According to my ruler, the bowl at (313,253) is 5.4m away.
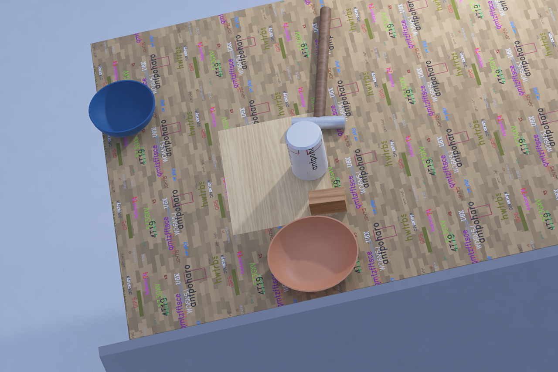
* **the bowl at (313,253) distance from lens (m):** 5.4
